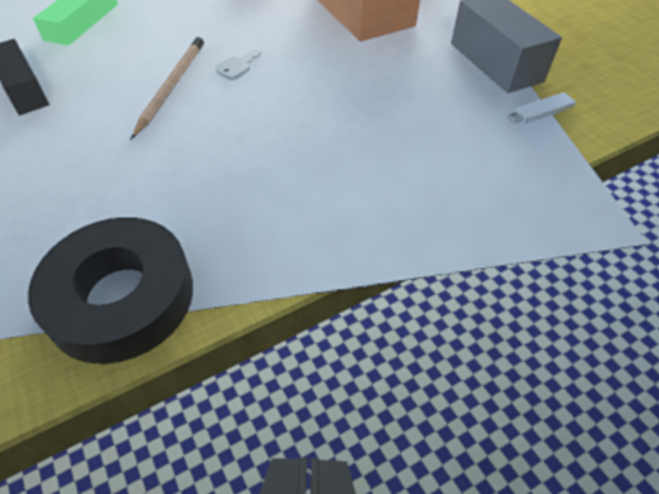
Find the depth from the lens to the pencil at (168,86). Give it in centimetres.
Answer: 34 cm
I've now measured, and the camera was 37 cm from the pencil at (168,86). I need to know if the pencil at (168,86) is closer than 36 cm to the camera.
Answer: no
